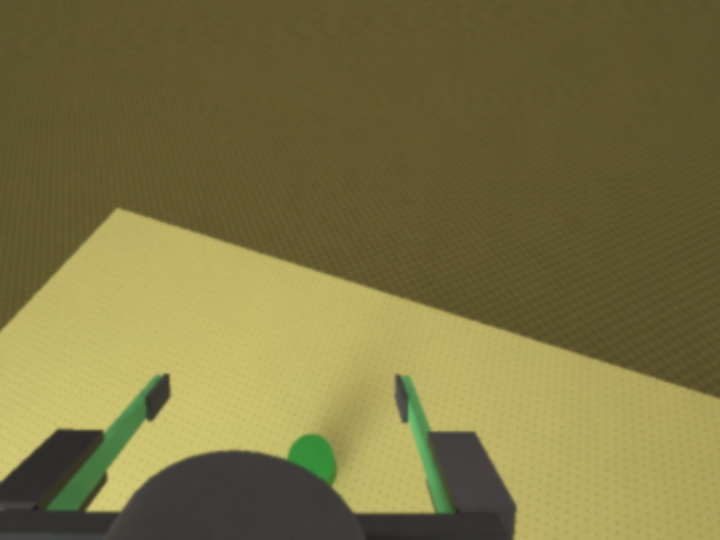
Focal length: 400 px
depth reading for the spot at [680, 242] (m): 1.76
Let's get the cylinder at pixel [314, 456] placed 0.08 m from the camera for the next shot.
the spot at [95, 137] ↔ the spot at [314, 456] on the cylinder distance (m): 2.5
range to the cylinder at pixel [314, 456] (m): 0.39
